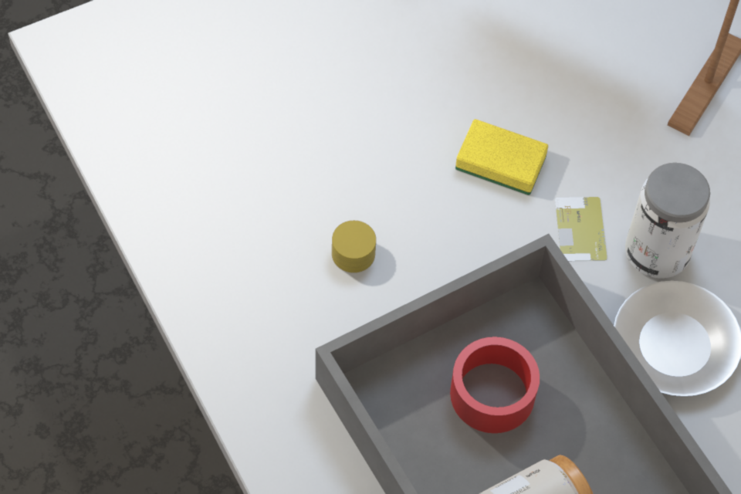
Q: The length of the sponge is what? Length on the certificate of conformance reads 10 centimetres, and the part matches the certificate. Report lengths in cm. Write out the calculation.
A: Actual size = 10.0 cm (from the question)
There's nothing to calculate: the length is 10.0 cm.
